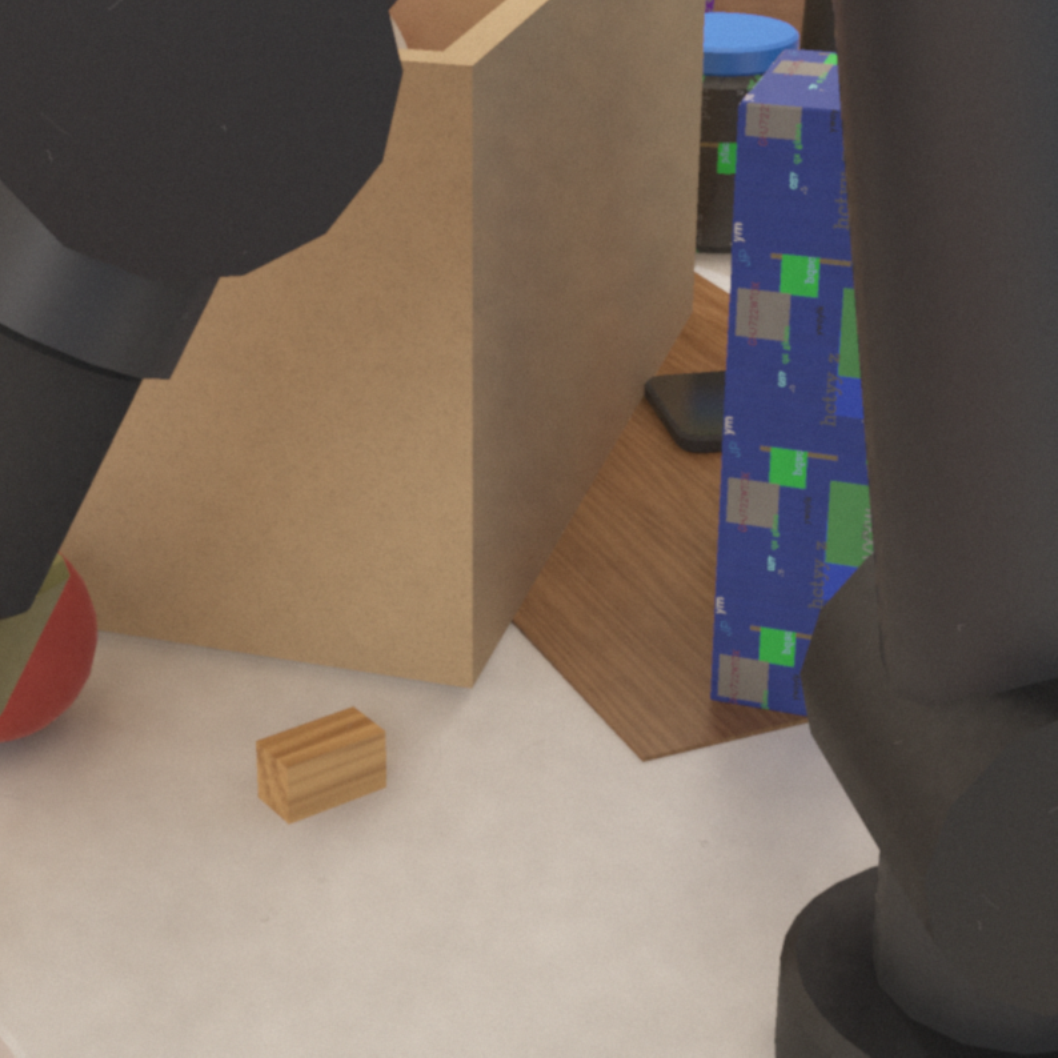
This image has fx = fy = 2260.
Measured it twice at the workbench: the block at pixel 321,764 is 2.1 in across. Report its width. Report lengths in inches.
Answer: 2.1 in
